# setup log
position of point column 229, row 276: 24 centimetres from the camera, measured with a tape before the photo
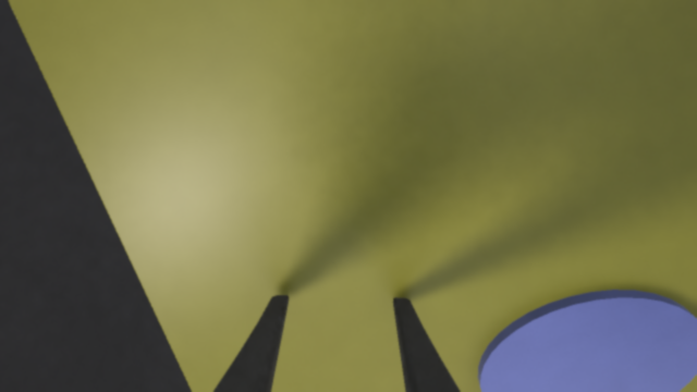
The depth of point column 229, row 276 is 24 centimetres.
